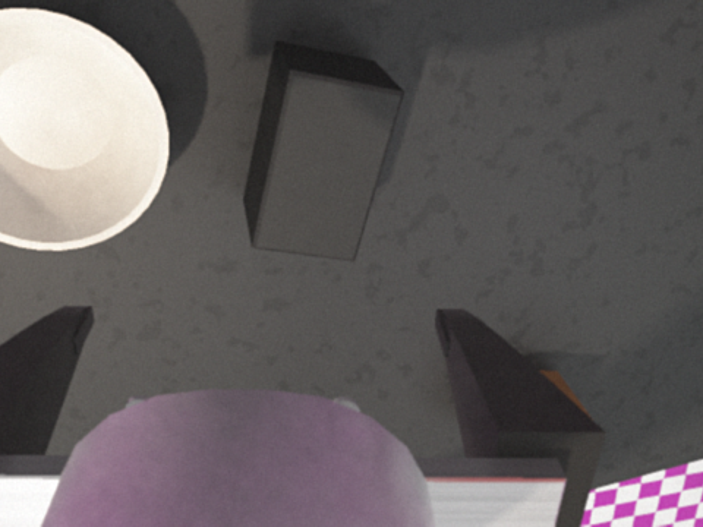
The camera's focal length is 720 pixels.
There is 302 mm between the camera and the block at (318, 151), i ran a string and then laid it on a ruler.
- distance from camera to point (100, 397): 409 mm
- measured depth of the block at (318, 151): 302 mm
